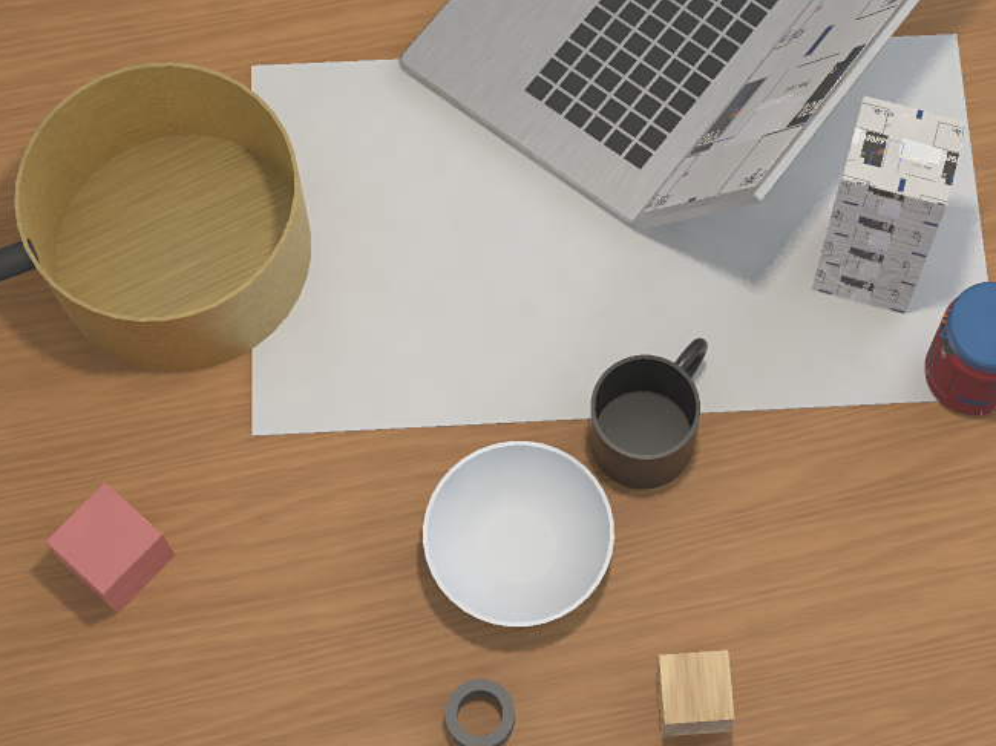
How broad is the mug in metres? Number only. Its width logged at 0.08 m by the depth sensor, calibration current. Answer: 0.08
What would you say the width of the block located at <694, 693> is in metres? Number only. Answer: 0.05
